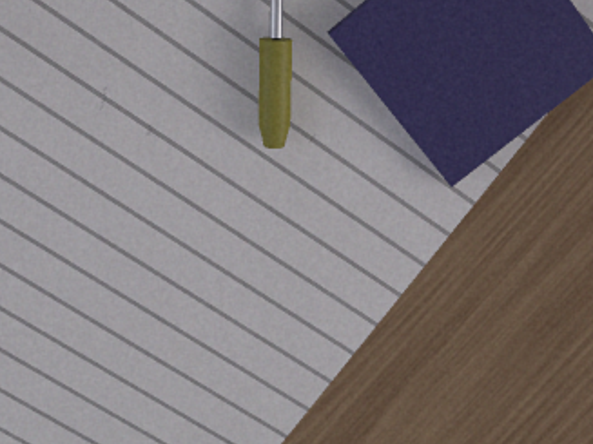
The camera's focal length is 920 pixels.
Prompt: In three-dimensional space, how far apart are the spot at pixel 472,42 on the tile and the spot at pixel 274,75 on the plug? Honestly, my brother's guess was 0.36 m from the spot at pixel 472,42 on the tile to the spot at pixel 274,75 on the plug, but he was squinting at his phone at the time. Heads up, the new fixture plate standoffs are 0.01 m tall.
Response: 0.06 m

